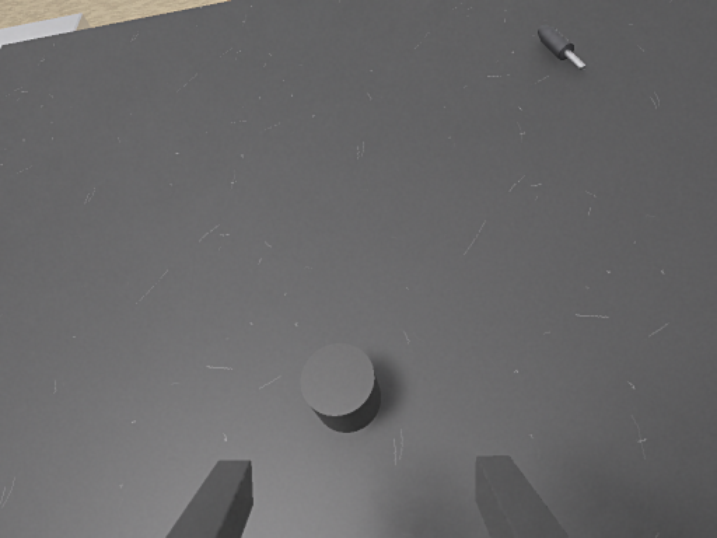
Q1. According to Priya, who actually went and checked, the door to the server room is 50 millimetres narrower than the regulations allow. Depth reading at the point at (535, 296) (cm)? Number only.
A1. 22.4

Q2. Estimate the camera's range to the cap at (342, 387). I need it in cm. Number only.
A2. 18.6

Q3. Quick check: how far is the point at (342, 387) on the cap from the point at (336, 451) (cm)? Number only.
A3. 3.3

